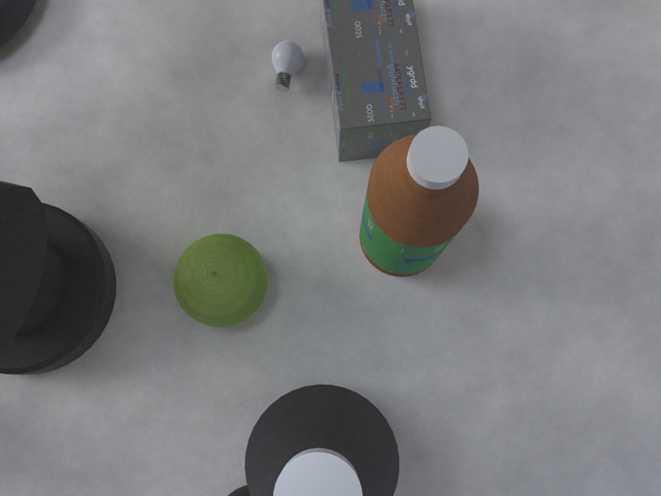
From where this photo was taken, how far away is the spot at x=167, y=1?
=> 23.8 inches.
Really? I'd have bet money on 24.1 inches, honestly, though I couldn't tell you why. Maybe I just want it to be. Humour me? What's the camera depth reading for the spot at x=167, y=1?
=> 23.8 inches.
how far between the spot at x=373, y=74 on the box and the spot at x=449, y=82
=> 4.1 inches.
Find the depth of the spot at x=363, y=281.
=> 22.1 inches.
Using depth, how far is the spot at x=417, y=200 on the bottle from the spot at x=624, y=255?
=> 9.8 inches.
